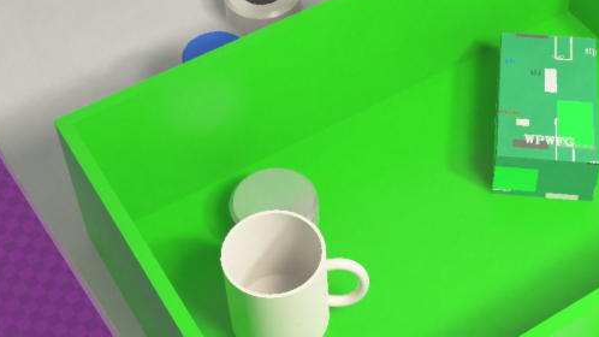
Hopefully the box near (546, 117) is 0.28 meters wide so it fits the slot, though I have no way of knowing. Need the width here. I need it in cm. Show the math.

Distance: about 117.2 cm
Opposite edges: (496, 114), (598, 118)
Apparent size = sqrt((598 - 496)^2 + (118 - 114)^2) = 102 px
Focal length: about 1190 px
True size = distance * apparent size / focal length = 117.2 * 102 / 1190 = 10.0 cm
